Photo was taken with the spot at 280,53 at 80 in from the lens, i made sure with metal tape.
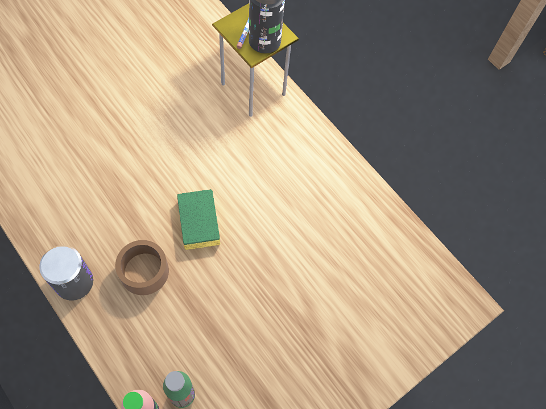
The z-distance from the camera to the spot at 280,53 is 80 in.
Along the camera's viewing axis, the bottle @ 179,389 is 32 in out.
